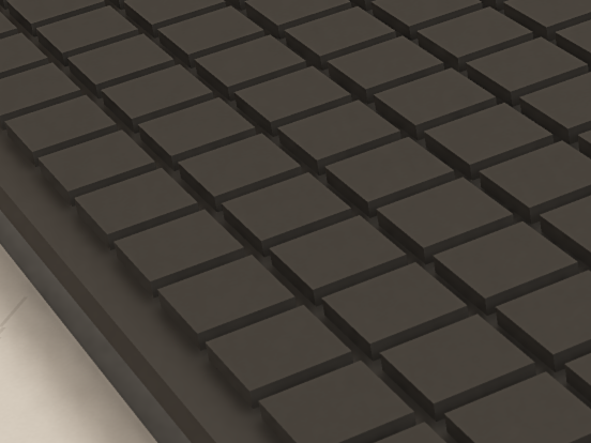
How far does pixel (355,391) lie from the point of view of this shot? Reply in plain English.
Its depth is about 28.7 cm.
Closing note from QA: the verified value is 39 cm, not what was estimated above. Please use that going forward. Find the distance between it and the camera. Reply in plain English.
According to the information above, 39 cm.
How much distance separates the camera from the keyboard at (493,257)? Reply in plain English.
The camera is 42.5 cm from the keyboard at (493,257).
